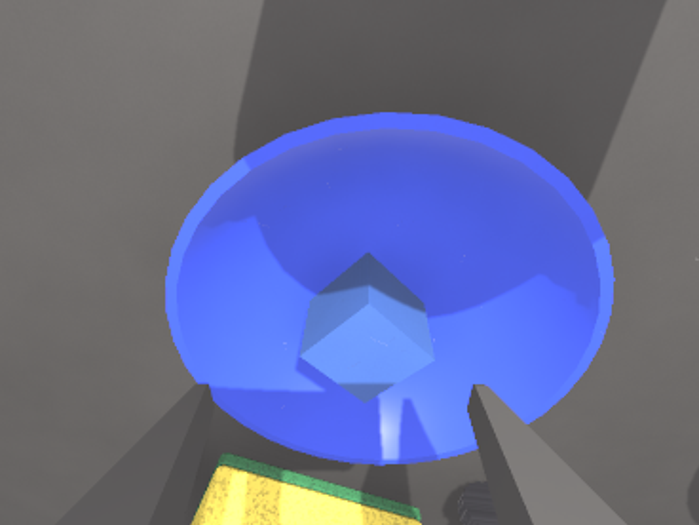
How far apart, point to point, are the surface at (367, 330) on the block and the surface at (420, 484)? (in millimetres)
~131 mm

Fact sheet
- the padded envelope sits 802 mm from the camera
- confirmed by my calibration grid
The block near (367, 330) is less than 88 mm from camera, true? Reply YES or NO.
NO

